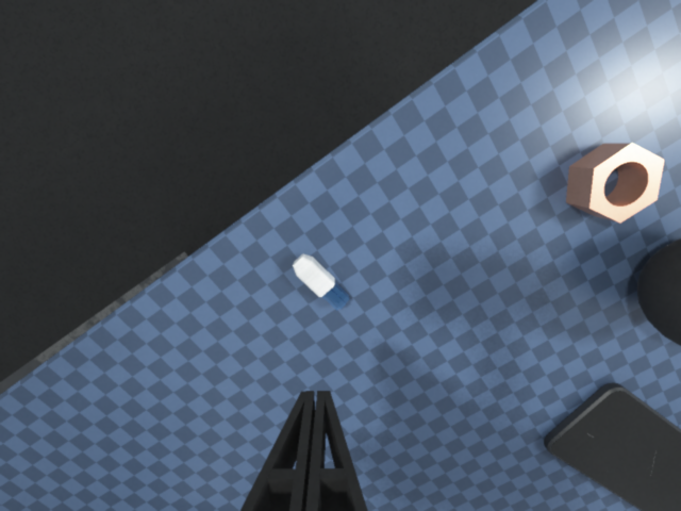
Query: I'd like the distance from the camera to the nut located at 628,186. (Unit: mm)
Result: Roughly 197 millimeters.
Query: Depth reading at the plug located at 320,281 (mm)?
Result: Roughly 206 millimeters.
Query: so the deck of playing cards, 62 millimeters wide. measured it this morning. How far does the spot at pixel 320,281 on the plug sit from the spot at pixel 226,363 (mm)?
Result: Roughly 99 millimeters.
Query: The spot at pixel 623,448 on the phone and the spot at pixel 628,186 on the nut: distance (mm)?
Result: Roughly 213 millimeters.
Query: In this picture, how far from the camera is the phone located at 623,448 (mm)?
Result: Roughly 263 millimeters.
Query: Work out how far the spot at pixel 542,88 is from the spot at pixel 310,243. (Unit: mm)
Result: Roughly 162 millimeters.
